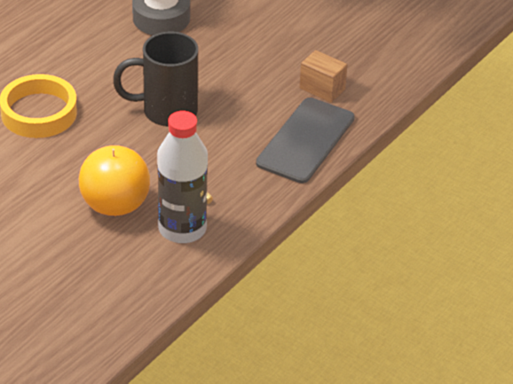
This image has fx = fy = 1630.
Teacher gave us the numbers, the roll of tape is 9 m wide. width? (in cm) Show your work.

9 m can't be right, so I'll go by the picture.
Distance from the camera ≈ 197.9 cm
Edges: (0, 106), (75, 106)
Size in the image = 75 - 0 = 75 px
Actual size = distance from the camera * size in the image / focal length = 197.9 * 75 / 1630 = 9.1 cm
